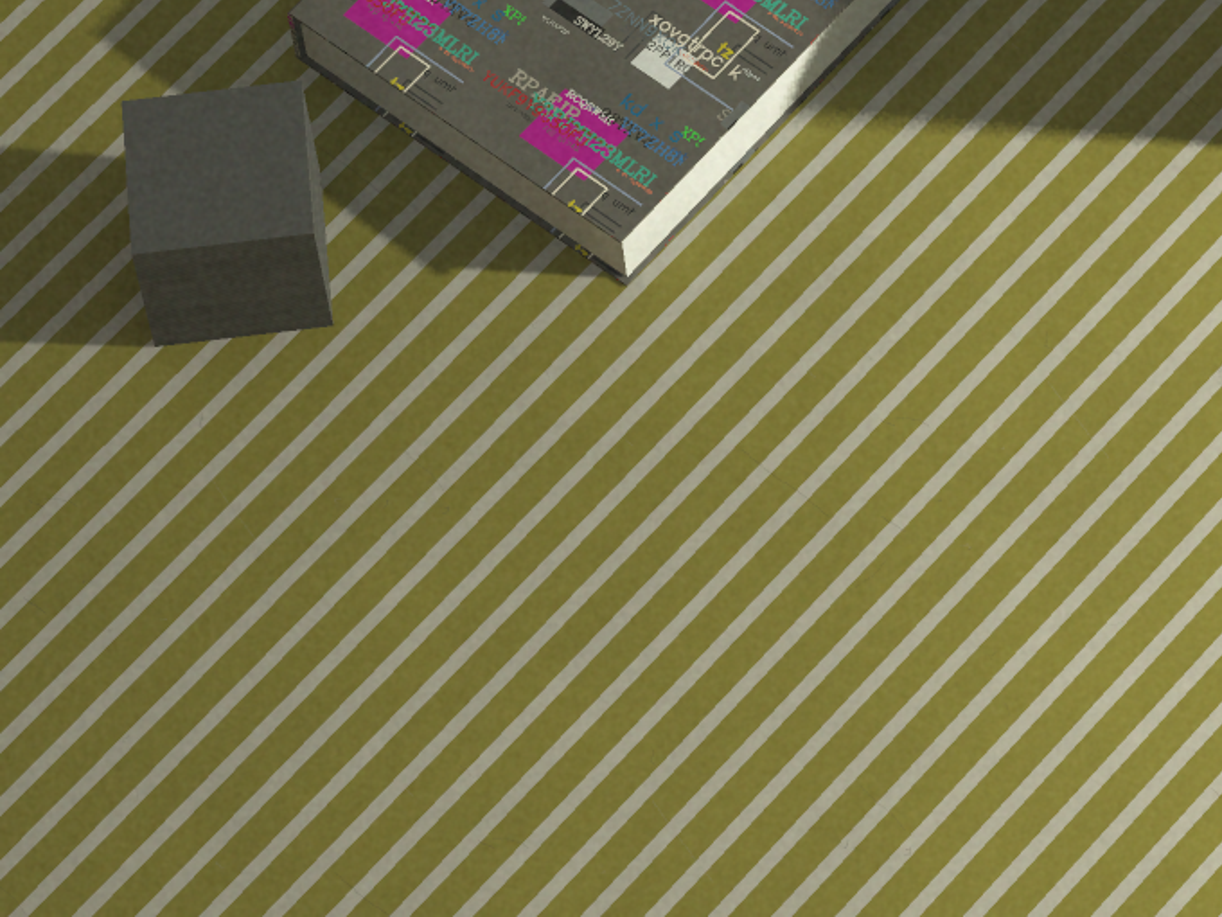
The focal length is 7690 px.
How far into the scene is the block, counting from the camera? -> The camera is 2.08 m from the block.
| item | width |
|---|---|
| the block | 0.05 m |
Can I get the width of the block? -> The answer is 0.05 m.
